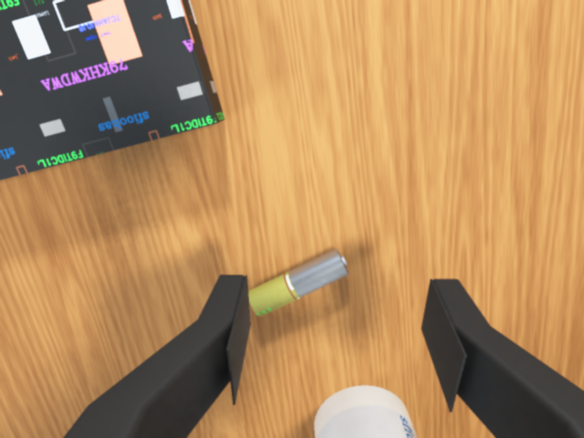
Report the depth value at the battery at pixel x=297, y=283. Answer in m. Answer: 0.192 meters.
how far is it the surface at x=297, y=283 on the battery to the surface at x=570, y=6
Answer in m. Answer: 0.169 meters.
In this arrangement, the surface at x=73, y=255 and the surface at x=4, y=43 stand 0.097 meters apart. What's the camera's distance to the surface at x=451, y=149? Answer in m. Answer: 0.183 meters.
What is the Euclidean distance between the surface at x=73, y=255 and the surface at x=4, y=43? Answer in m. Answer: 0.097 meters.
